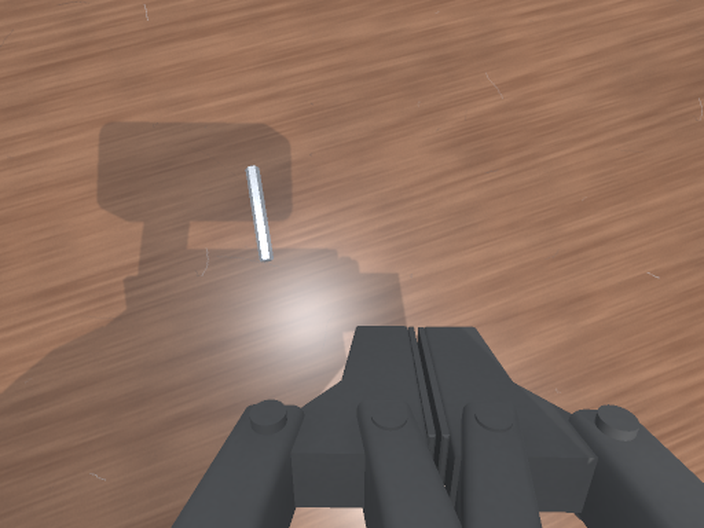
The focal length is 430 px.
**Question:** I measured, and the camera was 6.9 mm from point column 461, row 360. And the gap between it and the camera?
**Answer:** It looks closer to 6.9 cm, so I'd double-check that 6.9 mm.

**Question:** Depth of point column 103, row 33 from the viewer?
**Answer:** 19 cm.

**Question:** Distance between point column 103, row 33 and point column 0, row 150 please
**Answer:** 6.6 cm.

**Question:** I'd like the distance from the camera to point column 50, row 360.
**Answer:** 16.5 cm.

